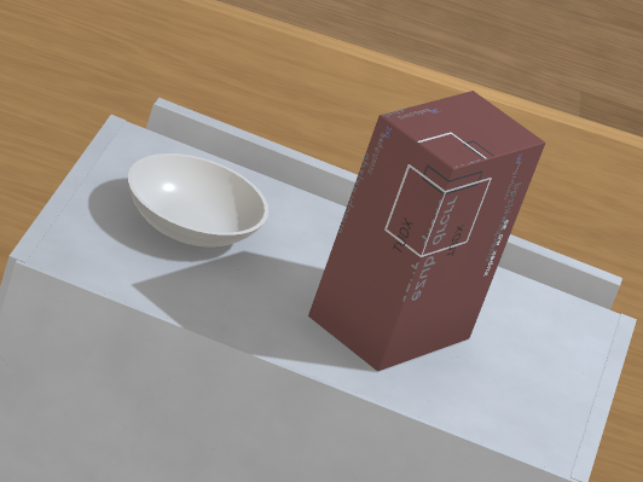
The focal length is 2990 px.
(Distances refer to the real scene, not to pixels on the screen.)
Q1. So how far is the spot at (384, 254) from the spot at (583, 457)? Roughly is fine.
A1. About 0.2 m

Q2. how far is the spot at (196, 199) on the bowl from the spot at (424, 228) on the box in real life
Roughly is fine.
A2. About 0.2 m

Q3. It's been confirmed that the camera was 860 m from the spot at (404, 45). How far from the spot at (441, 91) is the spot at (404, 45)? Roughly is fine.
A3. About 2.3 m

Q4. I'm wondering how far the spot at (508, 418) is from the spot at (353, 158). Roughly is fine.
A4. About 0.5 m

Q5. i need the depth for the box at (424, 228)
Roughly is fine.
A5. About 1.9 m

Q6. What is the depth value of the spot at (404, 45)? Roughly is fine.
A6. I think there's been a mix-up: it looks like 4.7 m, not 860 m.

